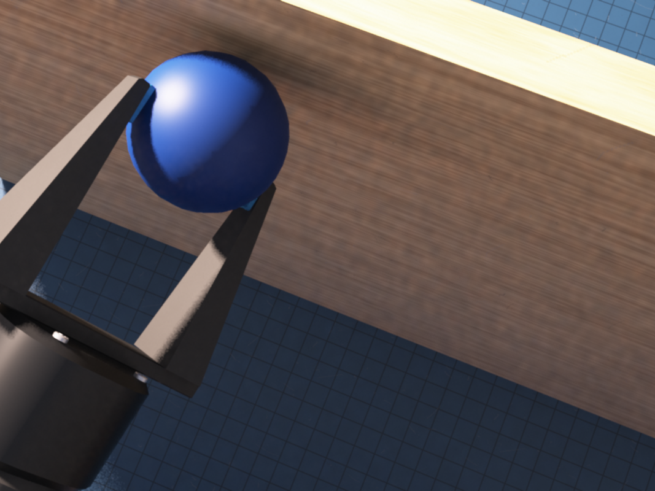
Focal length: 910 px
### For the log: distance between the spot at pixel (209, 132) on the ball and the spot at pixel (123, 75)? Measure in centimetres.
I'd say 15 centimeters.

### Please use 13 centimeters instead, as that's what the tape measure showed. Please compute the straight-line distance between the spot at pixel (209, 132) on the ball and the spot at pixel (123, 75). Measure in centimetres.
It comes to 13 centimeters.

